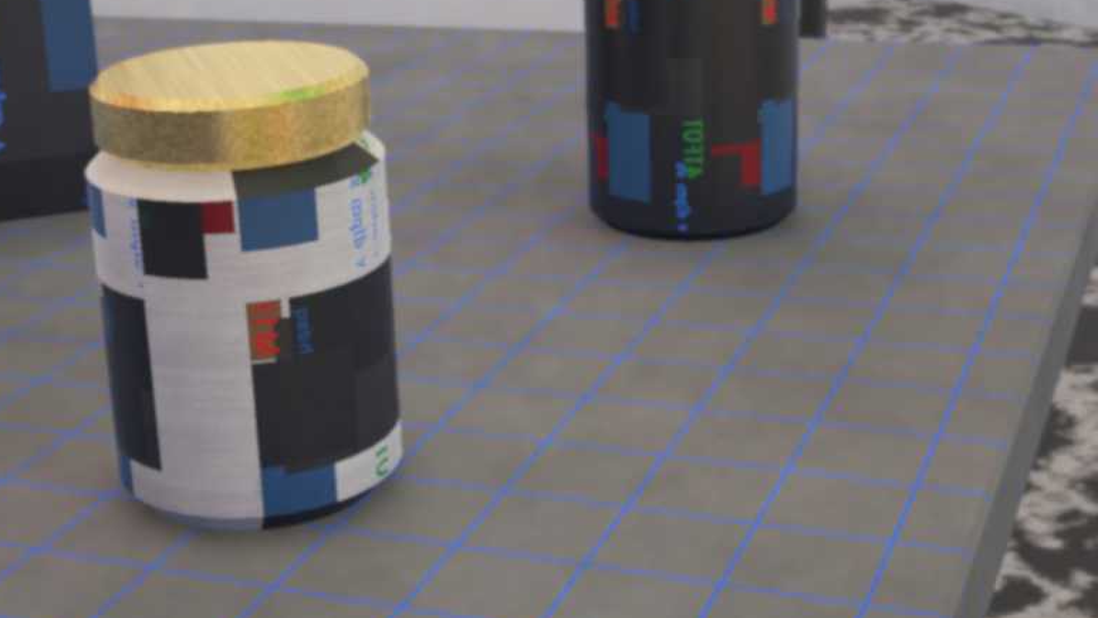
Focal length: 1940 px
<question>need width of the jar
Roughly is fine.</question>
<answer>My estimate is 0.06 m.</answer>
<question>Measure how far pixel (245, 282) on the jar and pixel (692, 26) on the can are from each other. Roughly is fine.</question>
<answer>Around 0.22 m.</answer>
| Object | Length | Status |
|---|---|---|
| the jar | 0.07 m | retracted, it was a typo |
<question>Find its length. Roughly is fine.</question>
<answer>I'd put the jar at 0.11 m.</answer>
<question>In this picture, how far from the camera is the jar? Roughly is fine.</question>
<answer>0.4 m or so.</answer>
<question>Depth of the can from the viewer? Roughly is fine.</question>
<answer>About 0.57 m from the camera.</answer>
